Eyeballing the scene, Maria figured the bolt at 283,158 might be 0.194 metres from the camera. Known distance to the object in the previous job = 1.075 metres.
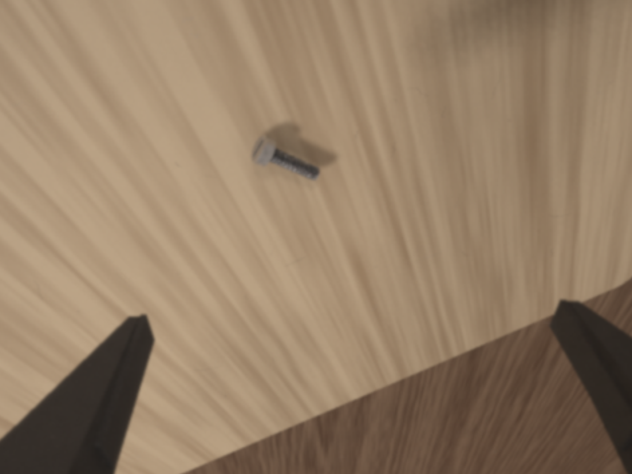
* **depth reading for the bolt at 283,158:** 0.179 metres
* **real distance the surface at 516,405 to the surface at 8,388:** 0.366 metres
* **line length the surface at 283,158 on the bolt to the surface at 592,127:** 0.149 metres
